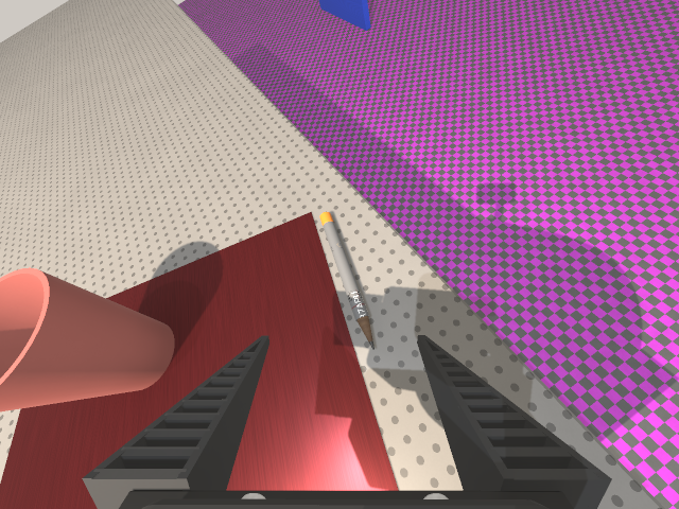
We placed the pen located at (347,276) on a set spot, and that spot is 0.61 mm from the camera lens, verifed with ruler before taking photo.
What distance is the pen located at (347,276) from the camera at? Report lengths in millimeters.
Roughly 175 mm. The 0.61 mm figure must have the wrong number or unit.
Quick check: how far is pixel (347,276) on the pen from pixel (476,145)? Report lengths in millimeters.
approx 1291 mm
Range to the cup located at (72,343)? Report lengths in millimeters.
The camera is 130 mm from the cup located at (72,343).
